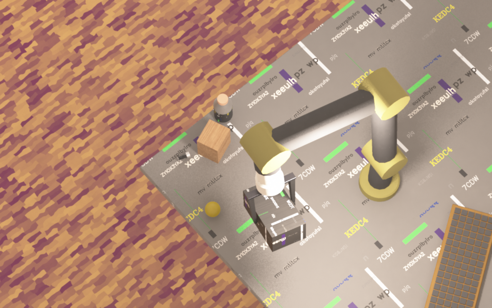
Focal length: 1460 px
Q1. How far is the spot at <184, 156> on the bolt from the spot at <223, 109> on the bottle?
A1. ~17 centimeters.

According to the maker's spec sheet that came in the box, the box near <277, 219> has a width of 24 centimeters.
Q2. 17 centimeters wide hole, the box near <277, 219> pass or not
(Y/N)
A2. N.

